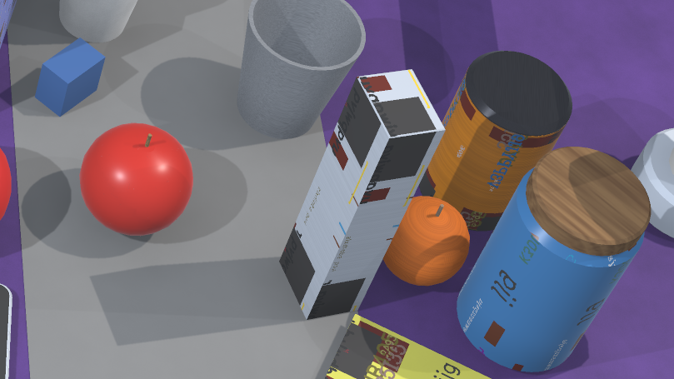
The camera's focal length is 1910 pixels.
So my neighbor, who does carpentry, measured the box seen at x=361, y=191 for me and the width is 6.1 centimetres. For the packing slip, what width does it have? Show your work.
Real span = 6.1 cm (from the question)
No estimate is needed, so the answer is 6.1 cm.
